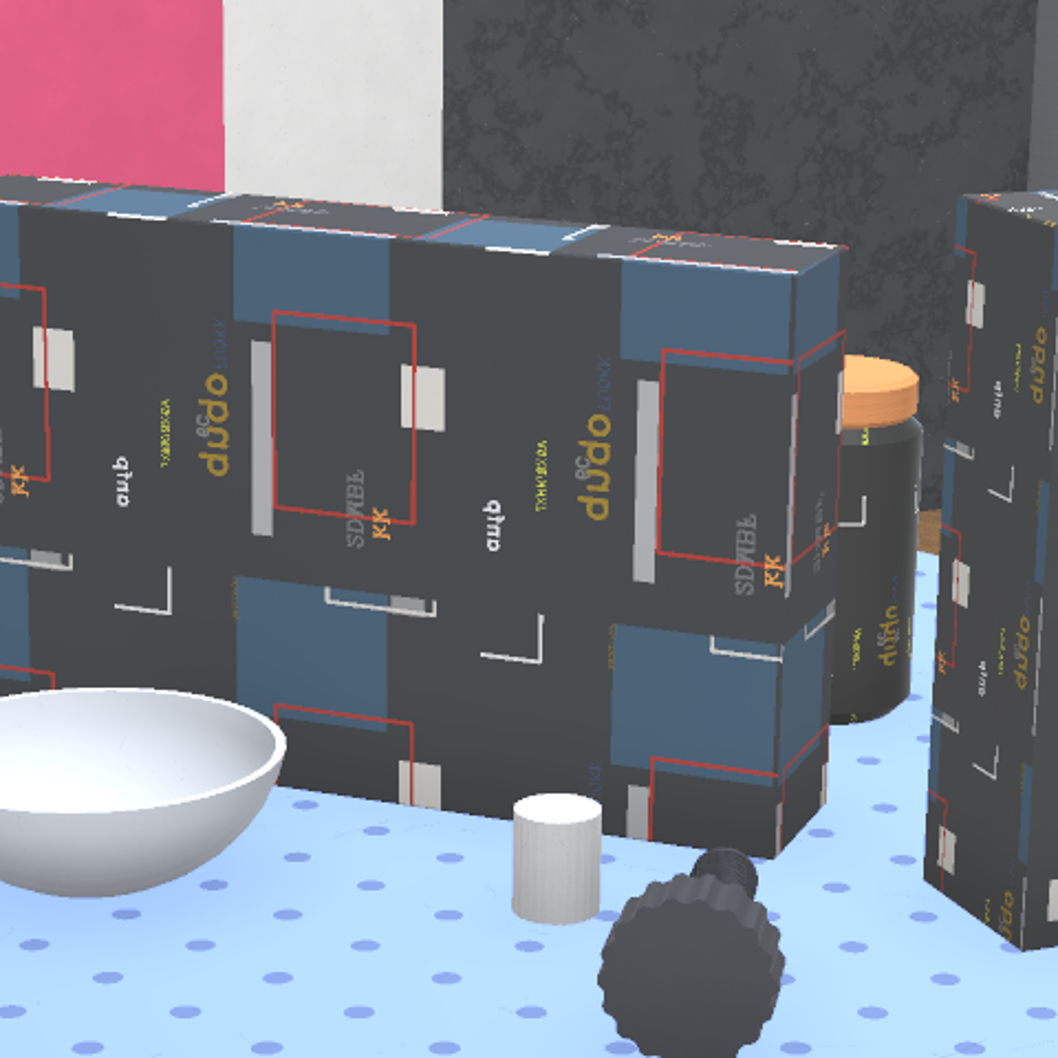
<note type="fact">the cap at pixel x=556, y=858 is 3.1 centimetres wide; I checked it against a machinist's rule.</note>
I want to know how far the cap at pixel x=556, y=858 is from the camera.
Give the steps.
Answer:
True size = 3.1 cm, as given
Opposite edges: (512, 859), (600, 859)
Apparent size = 600 - 512 = 88 px
Focal length ≈ 3180 px
Distance = focal length · true size / apparent size = 3180 · 3.1 / 88 = 112.0 cm
